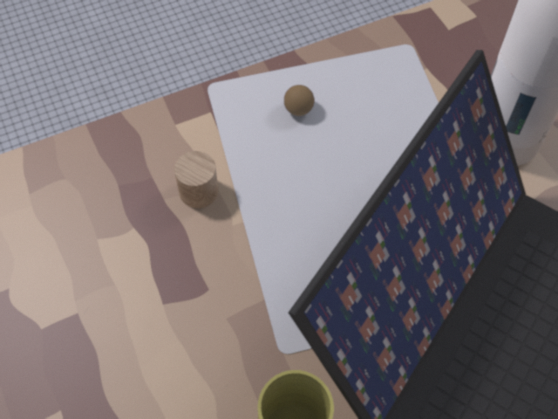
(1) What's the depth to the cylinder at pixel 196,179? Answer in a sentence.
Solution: The depth is 92 centimeters.
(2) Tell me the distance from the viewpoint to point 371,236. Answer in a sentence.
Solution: That's 73.8 centimeters.
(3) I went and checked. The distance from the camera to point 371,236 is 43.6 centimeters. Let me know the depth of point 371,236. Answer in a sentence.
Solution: The stated value is 43.6 centimeters.
